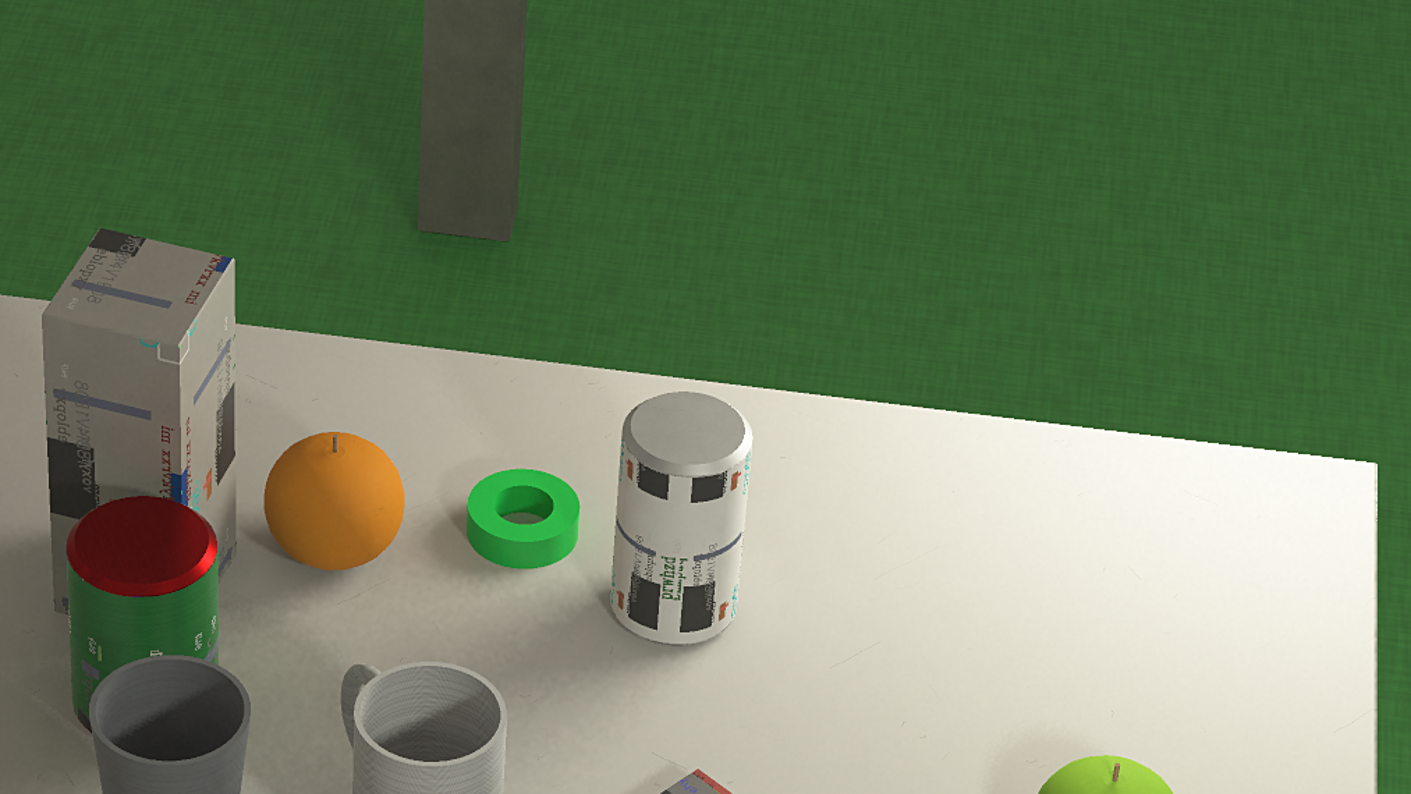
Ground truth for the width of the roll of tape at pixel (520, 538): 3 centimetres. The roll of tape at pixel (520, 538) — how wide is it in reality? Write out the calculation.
Actual span = 3.0 cm (given)
There's nothing to calculate: the width is 3.0 cm.
